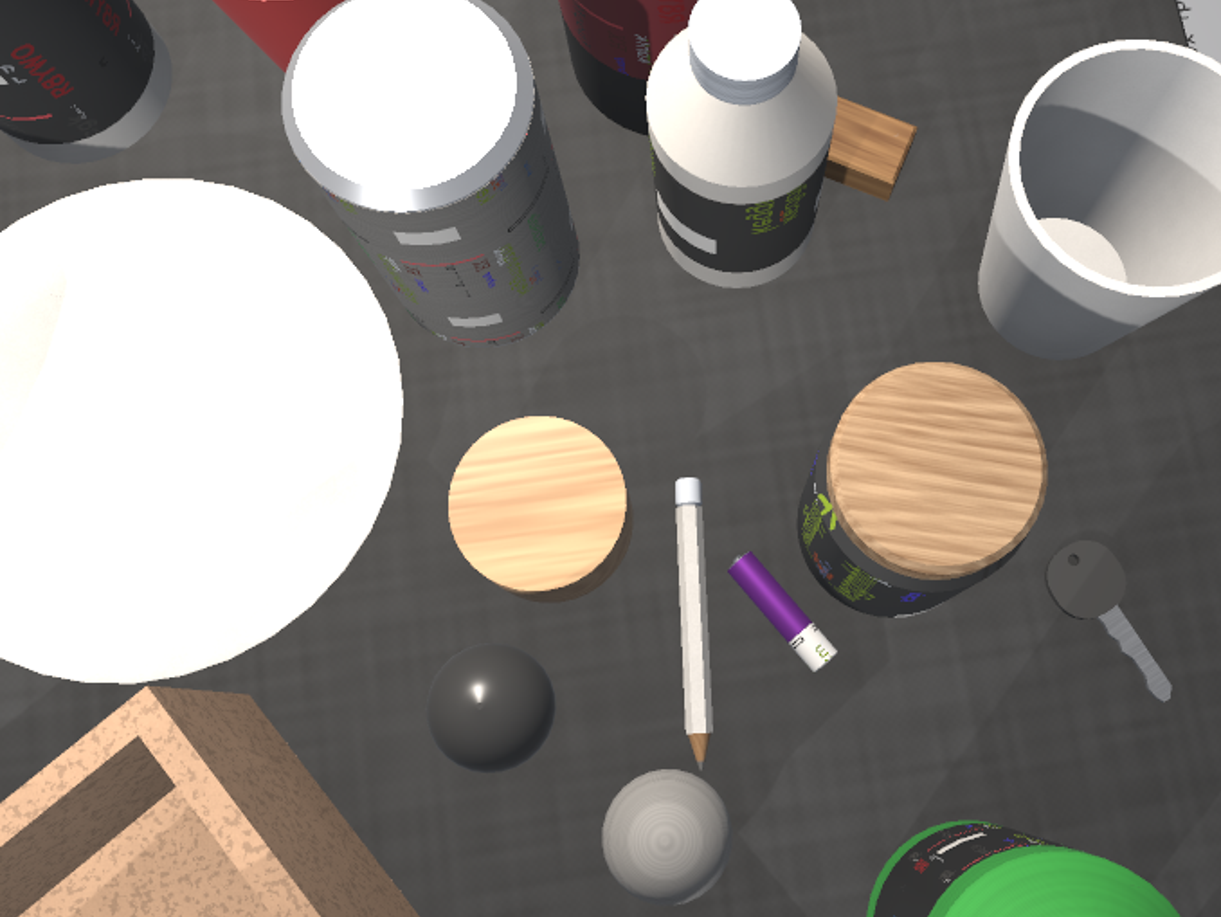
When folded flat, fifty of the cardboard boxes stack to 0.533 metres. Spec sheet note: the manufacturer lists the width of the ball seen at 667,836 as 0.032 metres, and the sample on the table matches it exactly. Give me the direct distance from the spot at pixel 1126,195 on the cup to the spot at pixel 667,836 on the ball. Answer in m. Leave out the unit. 0.213
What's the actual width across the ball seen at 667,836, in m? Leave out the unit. 0.032
